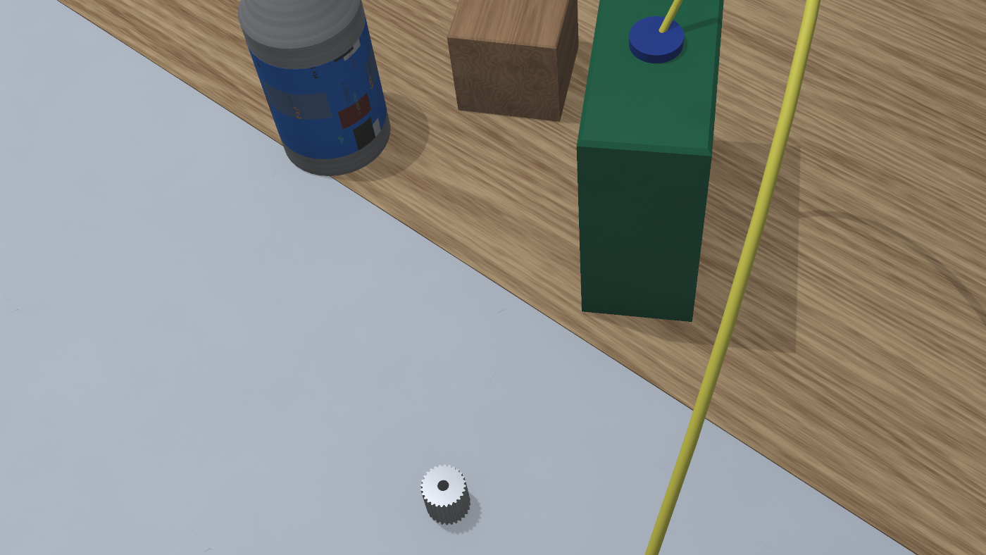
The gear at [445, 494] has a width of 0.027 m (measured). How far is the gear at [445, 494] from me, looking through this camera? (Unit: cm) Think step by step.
True span ~ 2.7 cm (your figure)
Edges: (424, 500), (467, 488)
Span in the image = sqrt((467 - 424)**2 + (500 - 488)**2) = 45 px
Focal length ~ 1160 px
Depth = focal length * true span / span in the image = 1160 * 2.7 / 45 = 69.6 cm
